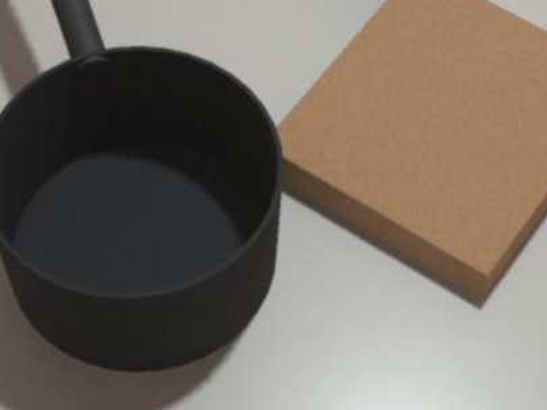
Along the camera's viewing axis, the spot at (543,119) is 0.912 m out.
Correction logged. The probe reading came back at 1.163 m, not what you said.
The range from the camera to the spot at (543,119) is 1.163 m.
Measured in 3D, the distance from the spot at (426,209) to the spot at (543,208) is 0.101 m.
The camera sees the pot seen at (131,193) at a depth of 1.157 m.
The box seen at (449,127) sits 1.158 m from the camera.
